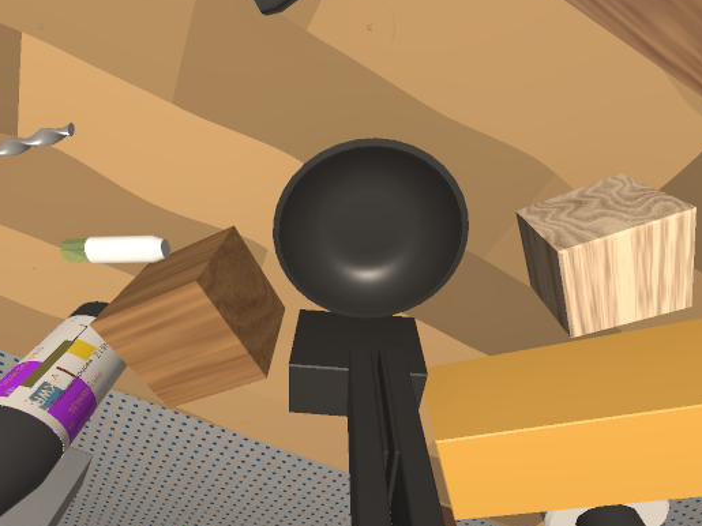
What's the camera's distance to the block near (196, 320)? 0.16 m
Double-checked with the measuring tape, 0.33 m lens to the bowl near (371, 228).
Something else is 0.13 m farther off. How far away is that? 0.46 m
